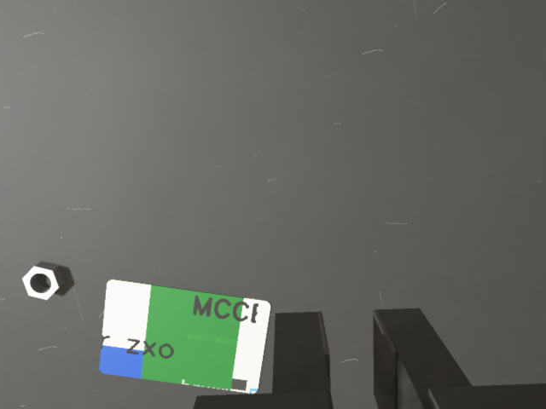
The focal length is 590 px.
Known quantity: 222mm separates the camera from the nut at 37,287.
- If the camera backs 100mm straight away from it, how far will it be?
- That comes to 322mm.
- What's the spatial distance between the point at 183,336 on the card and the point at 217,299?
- Straight line: 20mm.
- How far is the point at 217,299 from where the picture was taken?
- Depth: 224mm.
